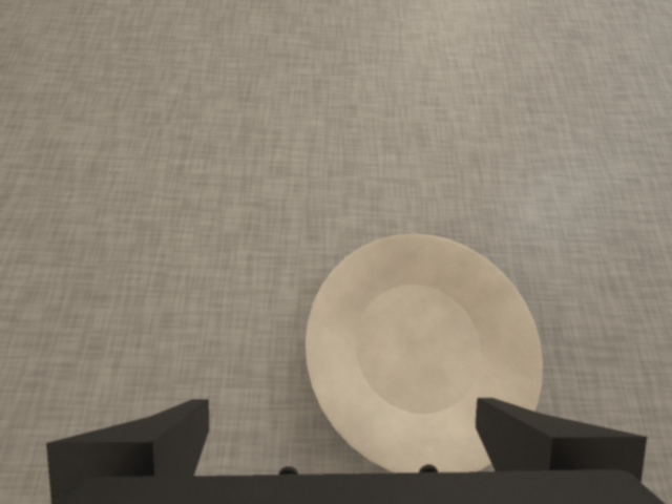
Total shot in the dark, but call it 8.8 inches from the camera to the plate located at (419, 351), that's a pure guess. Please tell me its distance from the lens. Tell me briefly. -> Estimated at 10.4 inches.
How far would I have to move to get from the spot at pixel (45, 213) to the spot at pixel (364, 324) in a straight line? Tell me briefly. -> About 10.7 inches, straight-line.
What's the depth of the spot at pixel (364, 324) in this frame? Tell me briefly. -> Estimated at 10.6 inches.
